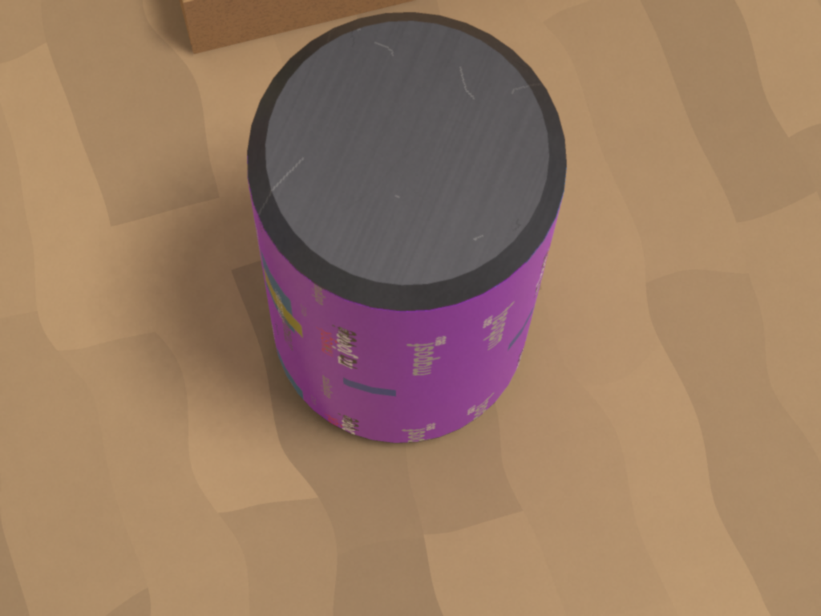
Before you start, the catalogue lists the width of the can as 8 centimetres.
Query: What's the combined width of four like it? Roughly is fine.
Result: 32 centimetres
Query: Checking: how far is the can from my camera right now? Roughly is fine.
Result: 49 centimetres
